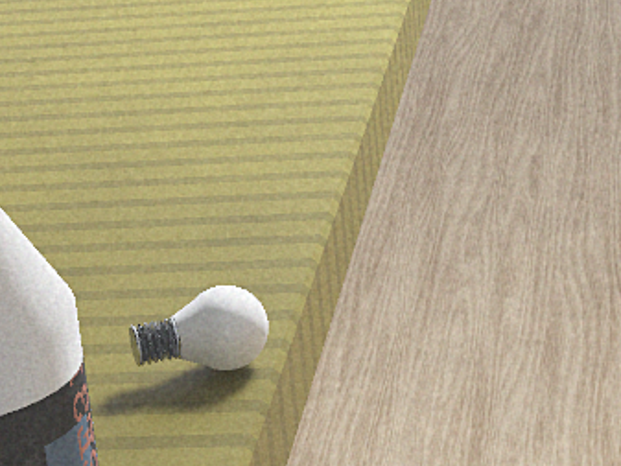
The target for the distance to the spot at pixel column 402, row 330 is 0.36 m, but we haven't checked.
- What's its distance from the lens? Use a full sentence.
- Seen from the camera, the spot at pixel column 402, row 330 lies at a depth of 2.659 m.
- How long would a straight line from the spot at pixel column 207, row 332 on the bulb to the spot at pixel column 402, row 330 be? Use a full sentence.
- The 3D distance between the spot at pixel column 207, row 332 on the bulb and the spot at pixel column 402, row 330 comes to 2.051 m.
